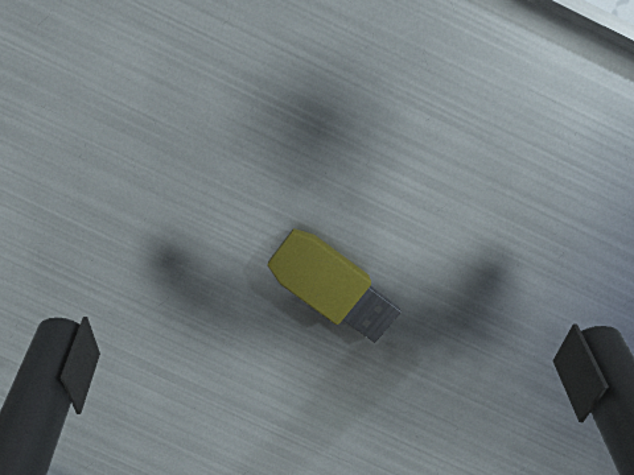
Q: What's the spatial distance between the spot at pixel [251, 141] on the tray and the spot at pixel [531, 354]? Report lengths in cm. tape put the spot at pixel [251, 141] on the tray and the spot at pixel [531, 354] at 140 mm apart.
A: 14 cm
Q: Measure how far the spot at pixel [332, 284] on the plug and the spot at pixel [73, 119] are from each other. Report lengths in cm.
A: ~11.8 cm
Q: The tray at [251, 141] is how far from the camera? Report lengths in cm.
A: ~20.8 cm
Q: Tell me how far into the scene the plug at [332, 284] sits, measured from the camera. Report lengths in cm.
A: ~20.8 cm
